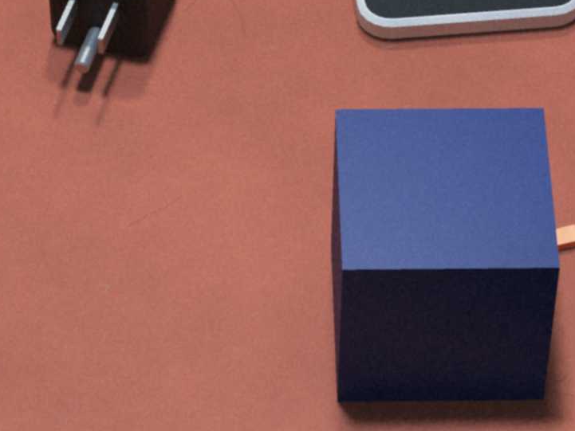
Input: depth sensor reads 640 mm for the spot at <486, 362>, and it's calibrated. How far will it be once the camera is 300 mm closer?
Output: 340 mm.
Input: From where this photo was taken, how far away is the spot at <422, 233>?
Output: 623 mm.
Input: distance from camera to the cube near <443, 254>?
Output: 619 mm.
